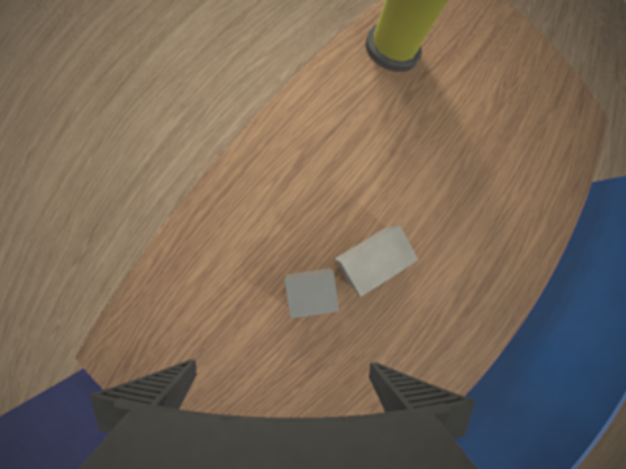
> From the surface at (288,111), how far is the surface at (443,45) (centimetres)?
Approx. 30.5 centimeters.
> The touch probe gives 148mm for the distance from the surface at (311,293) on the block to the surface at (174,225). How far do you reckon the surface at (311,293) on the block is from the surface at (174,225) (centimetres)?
14.8 centimeters.
